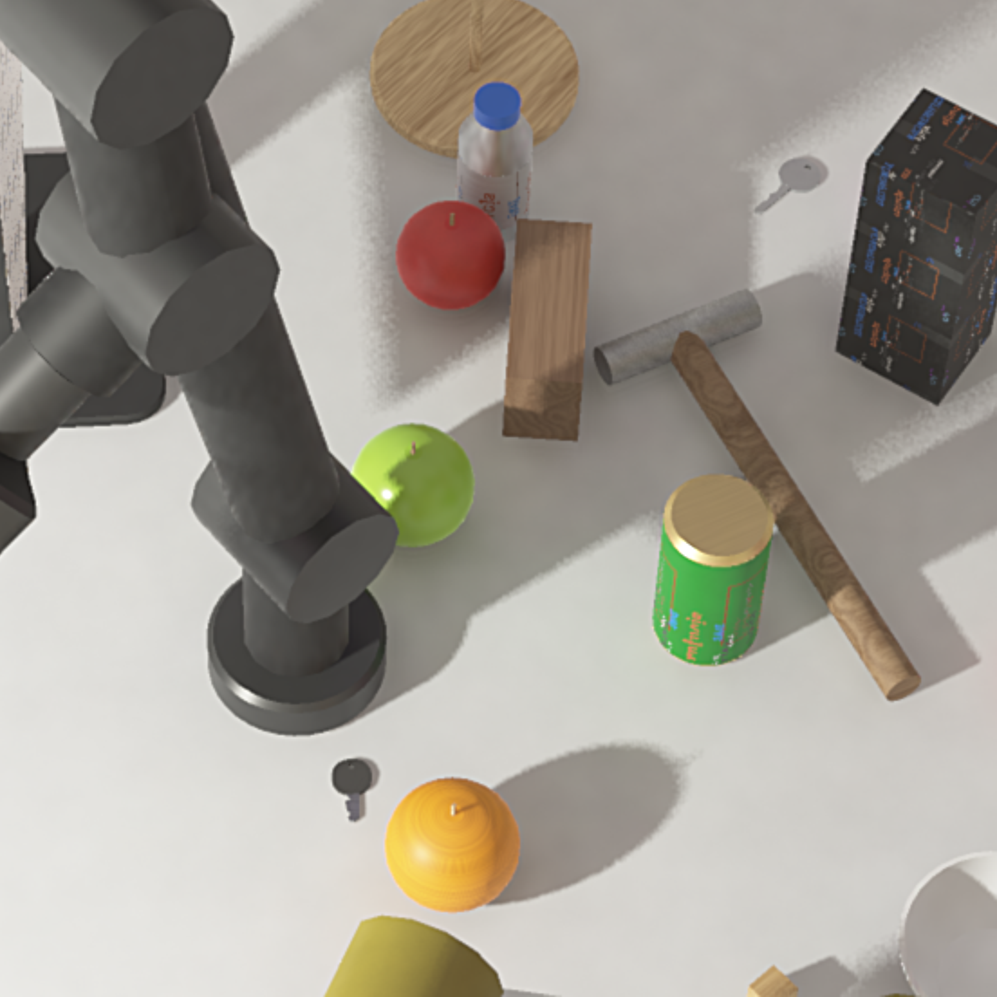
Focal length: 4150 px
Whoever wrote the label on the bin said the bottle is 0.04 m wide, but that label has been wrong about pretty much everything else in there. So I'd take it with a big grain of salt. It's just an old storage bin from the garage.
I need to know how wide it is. 0.05 m
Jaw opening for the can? 0.06 m
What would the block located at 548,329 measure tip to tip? 0.14 m
